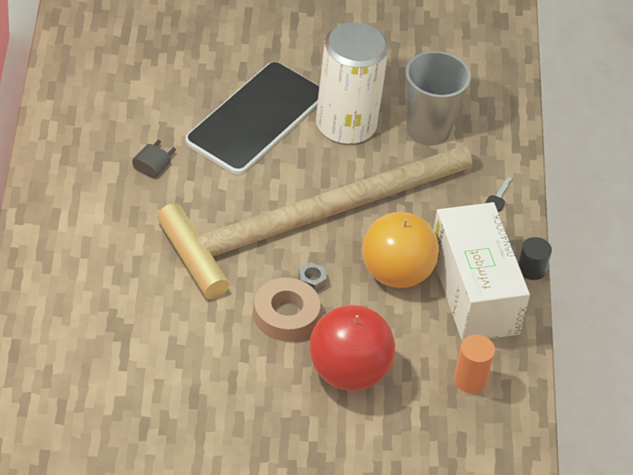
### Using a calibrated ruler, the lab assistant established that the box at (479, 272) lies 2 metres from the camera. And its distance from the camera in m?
2 metres

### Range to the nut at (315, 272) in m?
2.06 metres

